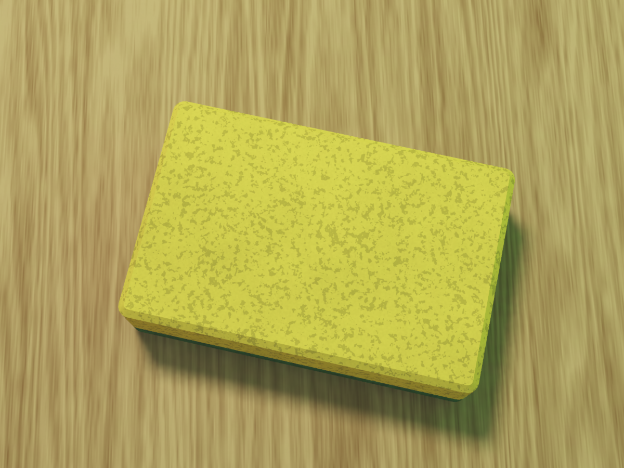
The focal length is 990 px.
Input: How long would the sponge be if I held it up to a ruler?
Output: ~4.2in
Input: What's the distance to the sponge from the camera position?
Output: ~11.5in
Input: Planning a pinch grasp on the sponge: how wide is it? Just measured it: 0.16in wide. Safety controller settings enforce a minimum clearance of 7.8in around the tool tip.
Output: Roughly 2.8in. The 0.16in figure must have the wrong number or unit.
